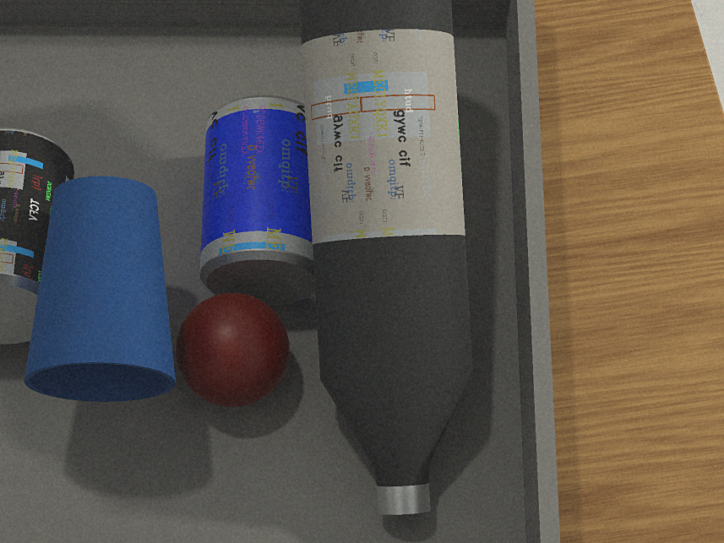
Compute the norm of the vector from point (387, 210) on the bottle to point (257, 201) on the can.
I'd say 93 mm.
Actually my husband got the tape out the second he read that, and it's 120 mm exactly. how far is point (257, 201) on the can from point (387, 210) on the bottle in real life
I get 120 mm.
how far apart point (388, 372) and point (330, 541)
148 mm
